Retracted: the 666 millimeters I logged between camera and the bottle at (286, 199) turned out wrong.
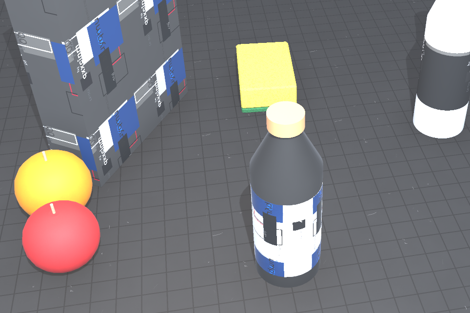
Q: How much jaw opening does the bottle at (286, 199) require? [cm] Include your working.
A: Distance: about 55.5 cm
Opposite edges: (251, 194), (322, 194)
Size in pixels = 322 - 251 = 71 px
Focal length: about 680 px
Real size = distance * size in pixels / focal length = 55.5 * 71 / 680 = 5.8 cm
